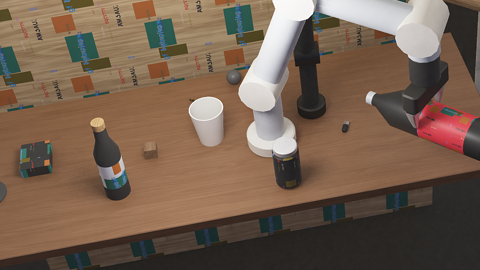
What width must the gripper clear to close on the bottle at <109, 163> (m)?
0.06 metres.
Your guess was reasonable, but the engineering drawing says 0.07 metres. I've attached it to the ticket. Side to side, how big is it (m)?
0.07 metres.
